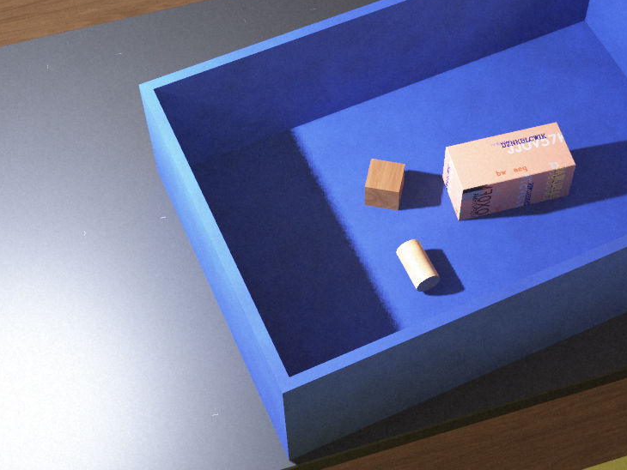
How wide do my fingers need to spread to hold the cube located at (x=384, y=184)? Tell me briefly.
0.04 m, roughly.
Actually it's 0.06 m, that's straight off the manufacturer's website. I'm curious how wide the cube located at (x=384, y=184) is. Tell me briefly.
0.06 m wide.
